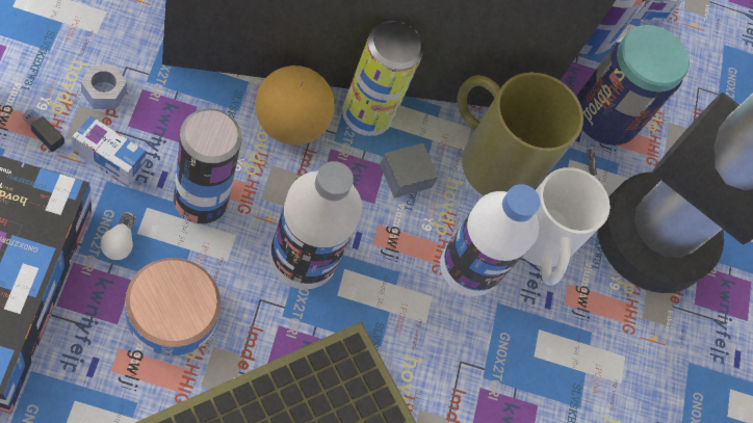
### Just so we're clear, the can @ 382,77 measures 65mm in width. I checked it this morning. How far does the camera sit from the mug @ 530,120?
around 1393mm

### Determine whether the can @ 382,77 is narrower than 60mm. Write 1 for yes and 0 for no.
0

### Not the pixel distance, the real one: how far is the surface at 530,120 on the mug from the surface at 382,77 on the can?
around 242mm

